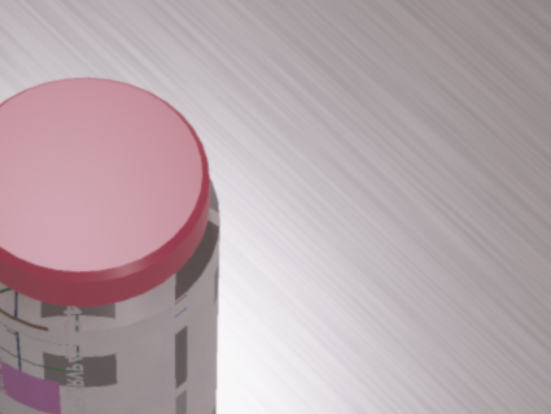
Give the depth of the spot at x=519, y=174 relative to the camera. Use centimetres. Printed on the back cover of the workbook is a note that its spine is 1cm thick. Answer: approx. 95.7 centimeters
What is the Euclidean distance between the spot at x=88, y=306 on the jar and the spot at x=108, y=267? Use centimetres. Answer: approx. 1.6 centimeters
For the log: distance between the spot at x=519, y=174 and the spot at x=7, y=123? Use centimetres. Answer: approx. 21.8 centimeters
